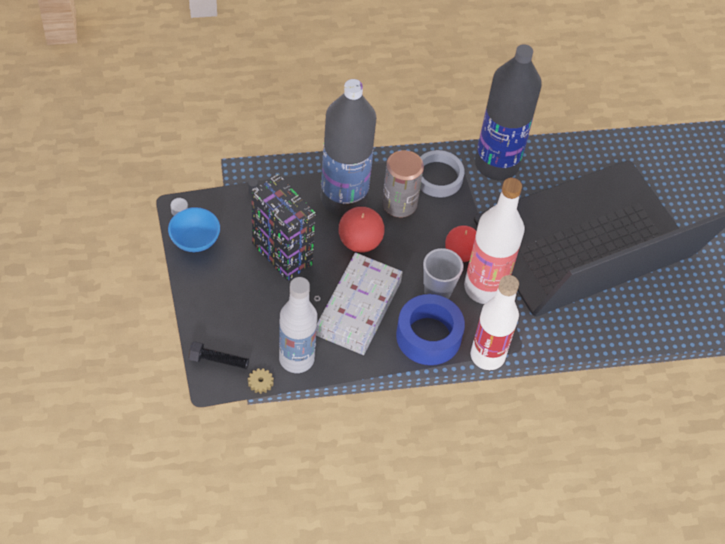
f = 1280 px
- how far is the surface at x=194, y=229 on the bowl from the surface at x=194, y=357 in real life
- Measured point to point, the surface at x=194, y=229 on the bowl and the surface at x=194, y=357 are 0.28m apart.
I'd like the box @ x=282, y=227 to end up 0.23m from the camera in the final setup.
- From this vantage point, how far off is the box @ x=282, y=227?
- Relative to the camera, the box @ x=282, y=227 sits at a depth of 2.16m.
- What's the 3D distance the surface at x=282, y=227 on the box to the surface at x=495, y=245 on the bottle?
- Straight-line distance, the surface at x=282, y=227 on the box to the surface at x=495, y=245 on the bottle: 0.36m.
